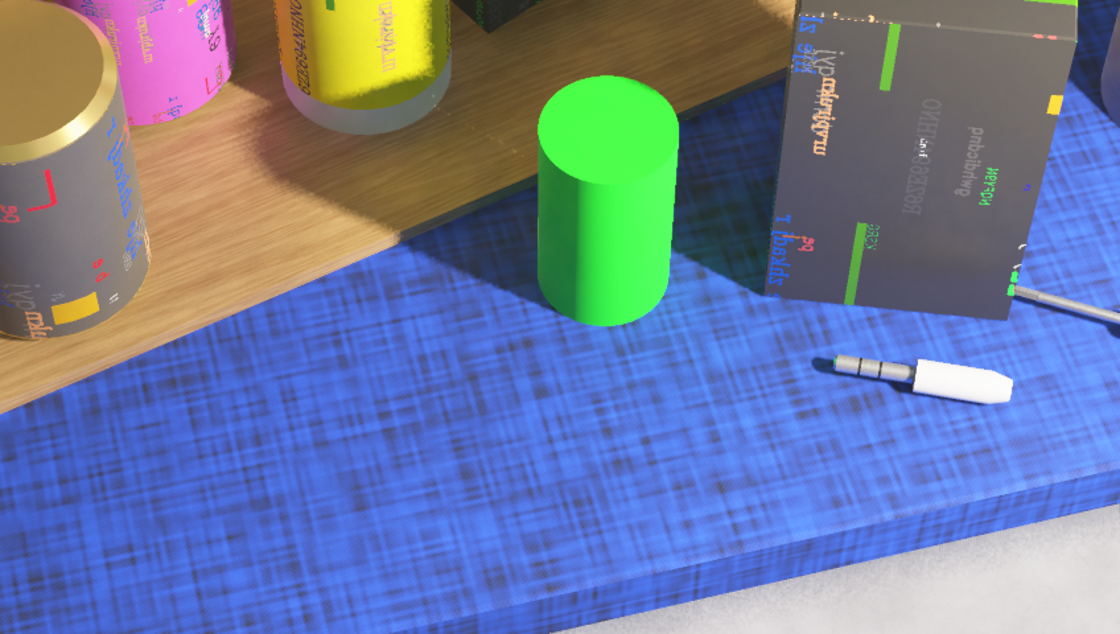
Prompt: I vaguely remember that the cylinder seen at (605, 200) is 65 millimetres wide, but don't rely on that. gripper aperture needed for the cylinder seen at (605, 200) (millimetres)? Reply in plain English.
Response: Somewhere near 48 mm.

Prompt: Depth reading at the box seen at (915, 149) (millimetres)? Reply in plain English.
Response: About 920 mm from the camera.

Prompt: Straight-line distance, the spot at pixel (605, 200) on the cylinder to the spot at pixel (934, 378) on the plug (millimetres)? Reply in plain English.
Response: Estimated: 140 mm.

